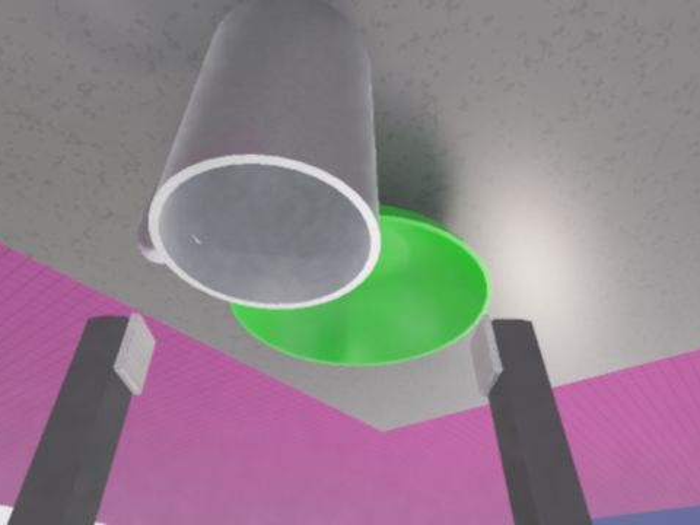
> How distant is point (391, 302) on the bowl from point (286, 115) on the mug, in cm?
23.6 cm
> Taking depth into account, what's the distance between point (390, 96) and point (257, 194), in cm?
8.3 cm
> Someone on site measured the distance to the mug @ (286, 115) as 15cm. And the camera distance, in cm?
15 cm
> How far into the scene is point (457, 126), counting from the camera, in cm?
26 cm
